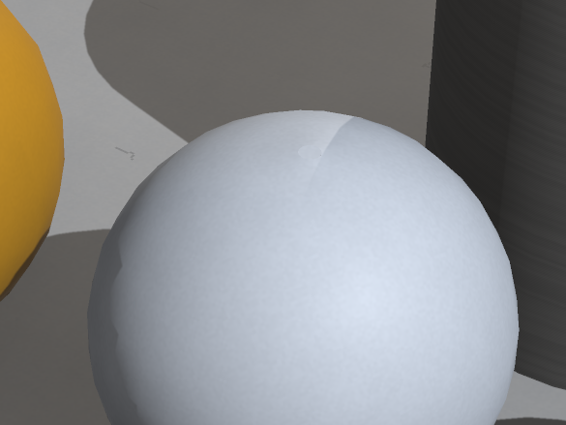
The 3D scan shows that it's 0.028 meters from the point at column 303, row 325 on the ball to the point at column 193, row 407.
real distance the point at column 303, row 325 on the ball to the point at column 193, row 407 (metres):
0.028
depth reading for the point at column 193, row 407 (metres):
0.421
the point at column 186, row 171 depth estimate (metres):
0.437
